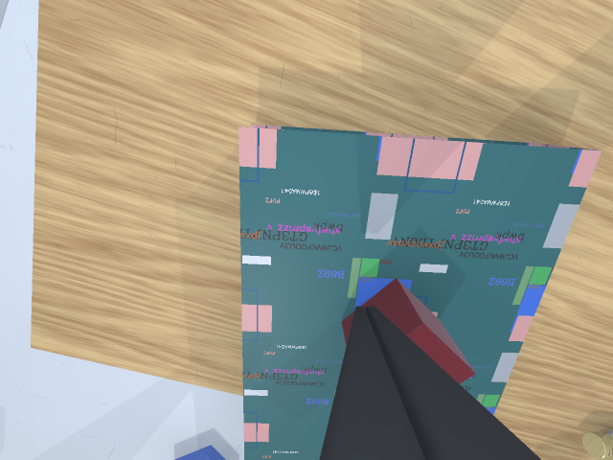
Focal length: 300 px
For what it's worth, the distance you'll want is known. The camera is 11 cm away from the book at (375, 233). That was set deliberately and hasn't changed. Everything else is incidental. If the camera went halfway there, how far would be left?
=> 5.5 cm
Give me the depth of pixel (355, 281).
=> about 11.7 cm
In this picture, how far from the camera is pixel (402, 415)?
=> about 5.1 cm
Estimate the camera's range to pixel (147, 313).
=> about 15.2 cm
